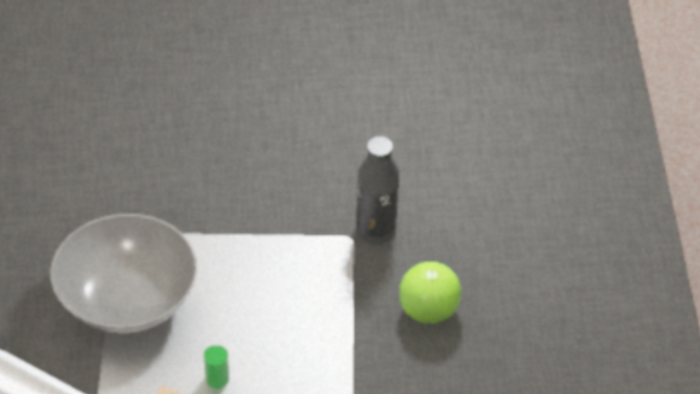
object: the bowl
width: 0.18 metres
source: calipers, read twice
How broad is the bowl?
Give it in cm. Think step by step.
Physical size = 18.0 cm (your figure)
There's nothing to calculate: the width is 18.0 cm.
